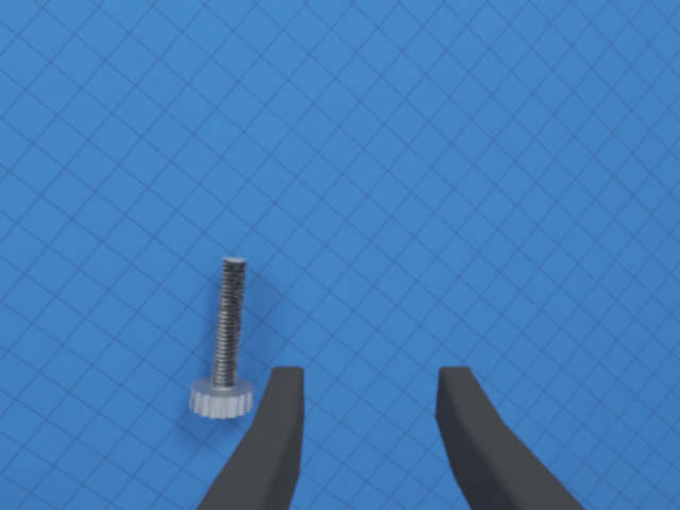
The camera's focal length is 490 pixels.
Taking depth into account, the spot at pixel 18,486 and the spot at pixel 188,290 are 4.7in apart.
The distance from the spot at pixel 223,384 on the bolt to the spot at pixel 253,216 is 3.1in.
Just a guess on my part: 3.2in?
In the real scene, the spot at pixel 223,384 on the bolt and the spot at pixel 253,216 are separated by 3.1in, point to point.
